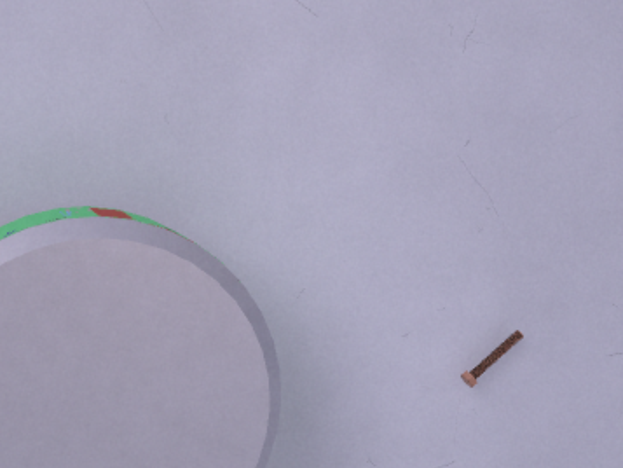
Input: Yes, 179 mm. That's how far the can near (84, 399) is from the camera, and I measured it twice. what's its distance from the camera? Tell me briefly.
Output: 179 mm from the camera.
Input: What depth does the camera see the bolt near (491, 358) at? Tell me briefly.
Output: 249 mm from the camera.
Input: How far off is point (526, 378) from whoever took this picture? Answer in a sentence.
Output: It's 259 mm away.
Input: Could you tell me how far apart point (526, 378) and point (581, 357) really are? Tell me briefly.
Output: Straight line: 20 mm.
